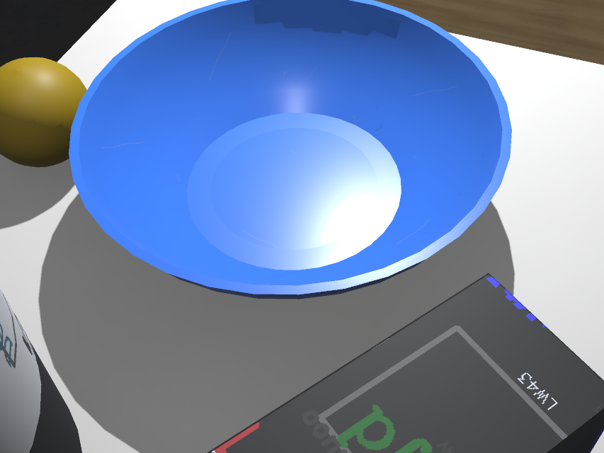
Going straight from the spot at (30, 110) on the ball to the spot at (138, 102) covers 0.037 m.
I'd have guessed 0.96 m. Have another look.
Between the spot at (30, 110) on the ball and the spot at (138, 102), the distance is 0.037 m.
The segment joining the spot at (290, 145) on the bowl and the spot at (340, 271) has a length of 0.066 m.
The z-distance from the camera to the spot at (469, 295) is 0.199 m.
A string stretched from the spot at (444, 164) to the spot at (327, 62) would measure 0.068 m.
